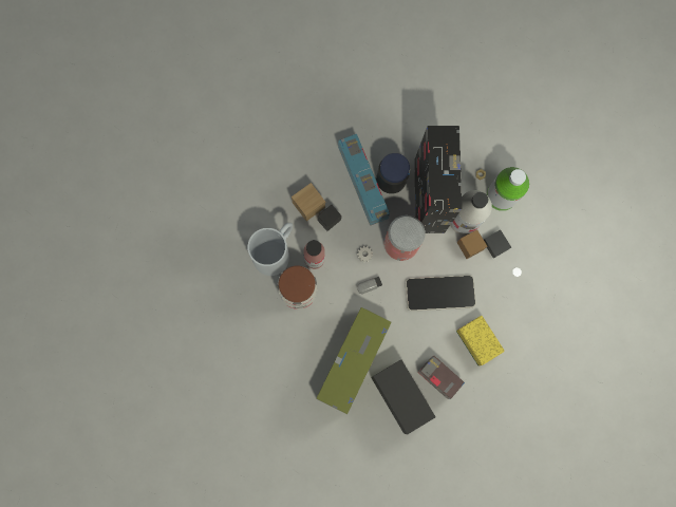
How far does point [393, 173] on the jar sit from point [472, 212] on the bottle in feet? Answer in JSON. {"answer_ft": 0.6}
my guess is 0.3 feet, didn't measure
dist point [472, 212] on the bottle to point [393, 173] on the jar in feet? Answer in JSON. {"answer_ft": 0.6}
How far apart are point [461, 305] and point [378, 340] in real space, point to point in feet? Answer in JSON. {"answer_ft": 0.7}
